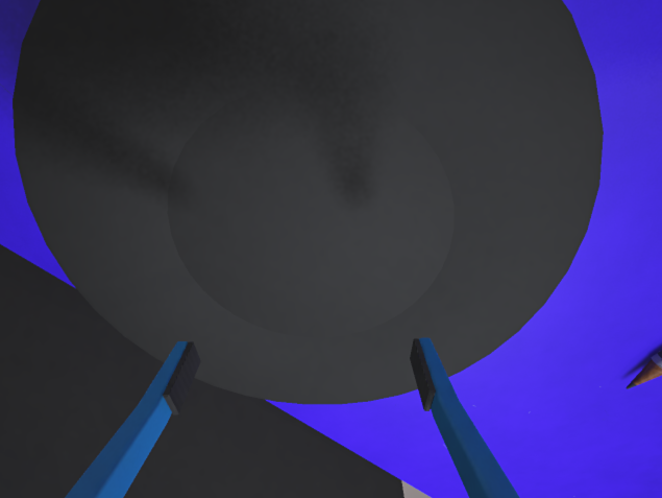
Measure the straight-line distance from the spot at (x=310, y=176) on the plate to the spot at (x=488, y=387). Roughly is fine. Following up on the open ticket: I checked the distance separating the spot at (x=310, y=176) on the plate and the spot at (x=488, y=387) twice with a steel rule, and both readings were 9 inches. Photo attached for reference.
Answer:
9 inches
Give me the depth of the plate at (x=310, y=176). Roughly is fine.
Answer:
6 inches
